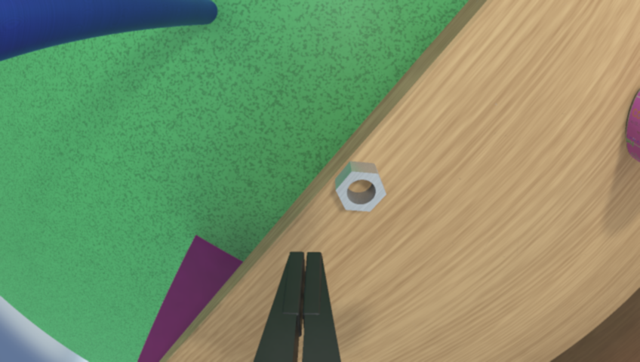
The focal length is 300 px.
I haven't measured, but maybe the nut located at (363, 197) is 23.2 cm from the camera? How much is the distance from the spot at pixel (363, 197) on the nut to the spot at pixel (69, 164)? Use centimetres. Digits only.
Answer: 163.7
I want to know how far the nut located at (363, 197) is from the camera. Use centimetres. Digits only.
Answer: 18.1
